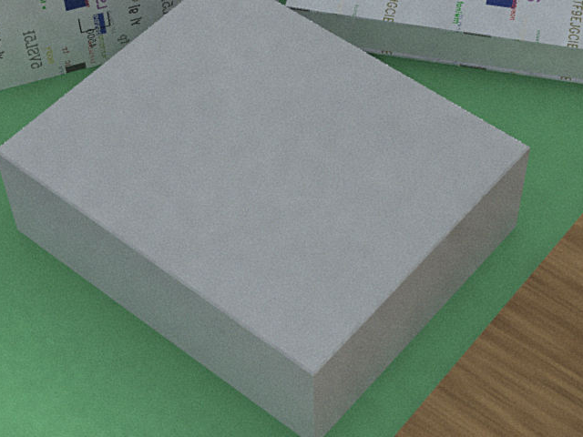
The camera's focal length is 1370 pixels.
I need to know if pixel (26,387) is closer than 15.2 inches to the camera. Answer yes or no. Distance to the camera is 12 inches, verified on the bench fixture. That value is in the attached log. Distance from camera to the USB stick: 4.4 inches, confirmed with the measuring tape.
Yes.
